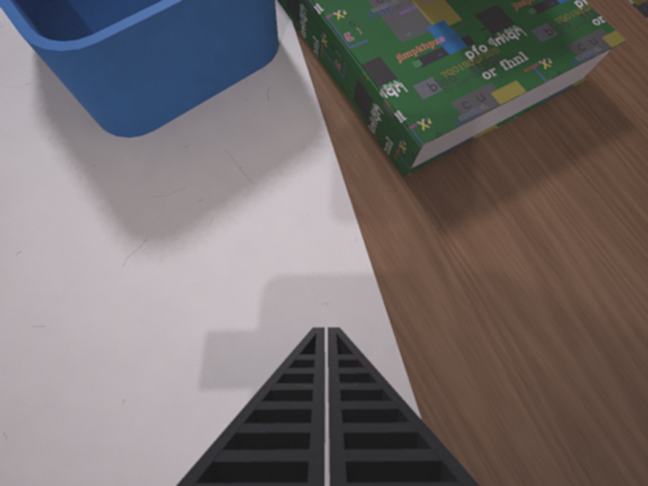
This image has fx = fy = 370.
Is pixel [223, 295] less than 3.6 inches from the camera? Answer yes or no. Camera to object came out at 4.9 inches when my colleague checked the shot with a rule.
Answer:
no
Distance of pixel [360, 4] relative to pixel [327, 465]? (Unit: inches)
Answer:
around 6.4 inches
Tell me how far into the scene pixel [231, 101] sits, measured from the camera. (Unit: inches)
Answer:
around 5.9 inches
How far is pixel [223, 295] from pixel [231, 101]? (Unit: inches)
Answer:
around 3.2 inches
